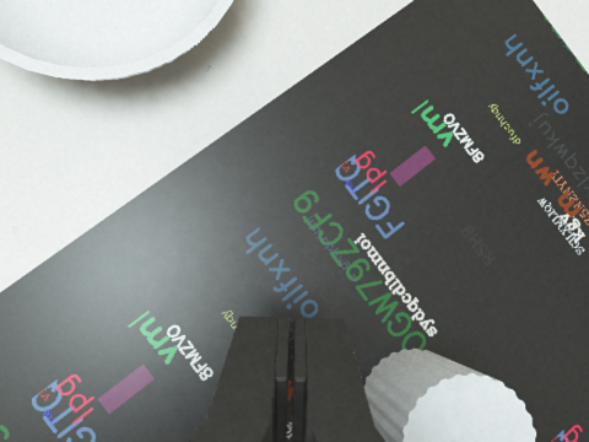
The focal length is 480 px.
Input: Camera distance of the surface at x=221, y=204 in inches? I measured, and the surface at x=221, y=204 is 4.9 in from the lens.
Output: 4.9
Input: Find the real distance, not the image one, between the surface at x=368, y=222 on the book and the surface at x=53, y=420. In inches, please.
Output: 3.6
